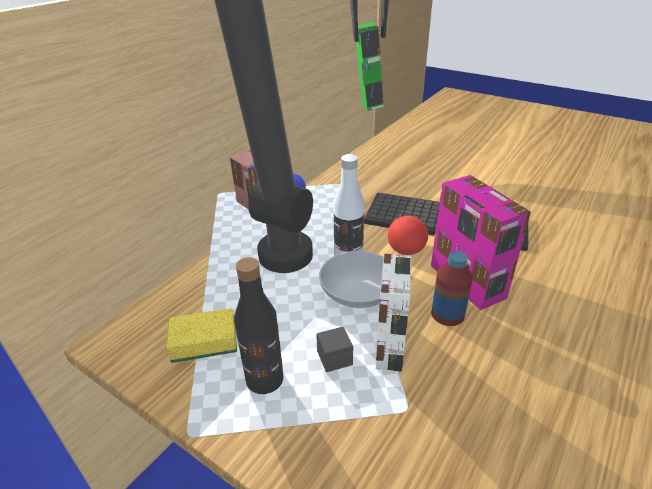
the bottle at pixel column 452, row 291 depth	79 cm
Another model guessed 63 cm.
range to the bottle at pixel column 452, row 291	79 cm
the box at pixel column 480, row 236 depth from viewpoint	81 cm
